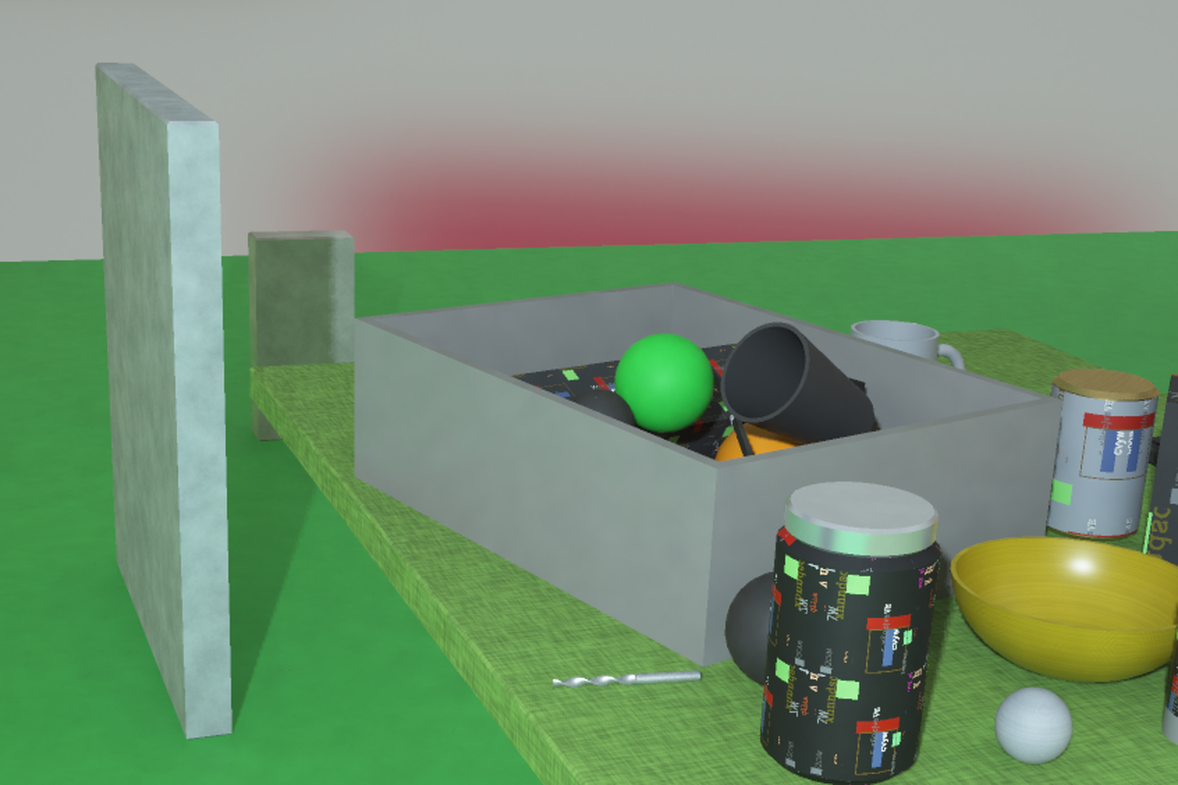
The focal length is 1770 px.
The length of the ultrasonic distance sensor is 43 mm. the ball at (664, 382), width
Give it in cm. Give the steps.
Distance from the camera: about 116.5 cm
Opposite edges: (629, 406), (705, 355)
Apparent span = sqrt((705 - 629)^2 + (406 - 355)^2) = 92 px
Actual span = distance from the camera * apparent span / focal length = 116.5 * 92 / 1770 = 6.1 cm
